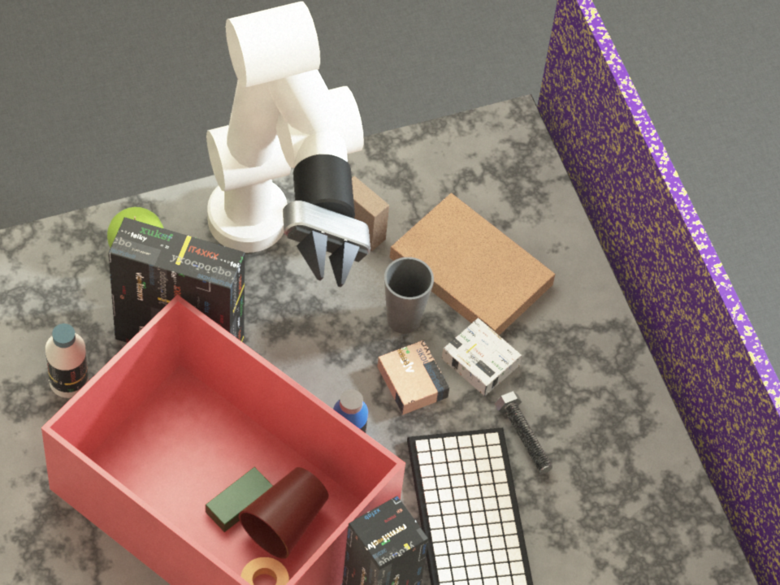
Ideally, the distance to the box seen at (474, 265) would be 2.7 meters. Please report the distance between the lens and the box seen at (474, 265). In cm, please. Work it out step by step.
Actual size ≈ 19.9 cm
Edge pixels: (418, 222), (526, 309)
Size in the image = √((526 − 418)² + (309 − 222)²) = 139 px
Focal length ≈ 2390 px
Depth = focal length × actual size ÷ size in the image = 2390 × 19.9 ÷ 139 = 342.2 cm
